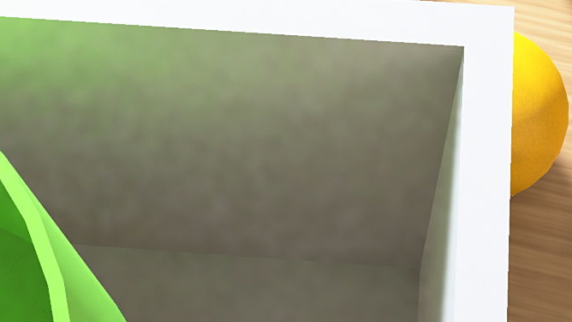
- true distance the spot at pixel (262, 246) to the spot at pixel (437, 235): 10 cm
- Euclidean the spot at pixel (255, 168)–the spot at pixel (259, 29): 9 cm
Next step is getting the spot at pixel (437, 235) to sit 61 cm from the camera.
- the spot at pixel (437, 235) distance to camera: 40 cm
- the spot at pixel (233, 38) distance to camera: 35 cm
